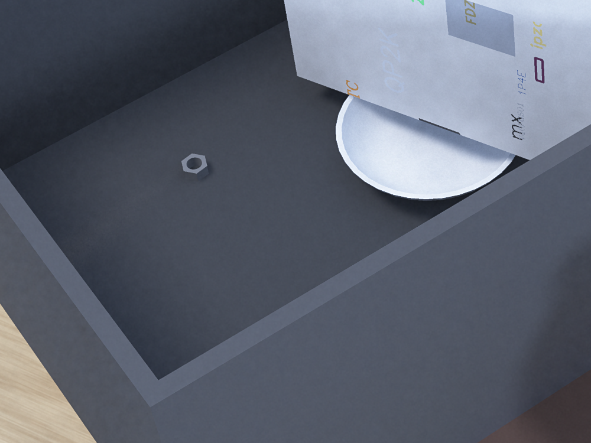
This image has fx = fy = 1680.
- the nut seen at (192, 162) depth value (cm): 90.4
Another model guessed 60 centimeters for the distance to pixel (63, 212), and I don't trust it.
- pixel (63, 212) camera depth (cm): 89.5
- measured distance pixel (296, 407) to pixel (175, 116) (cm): 30
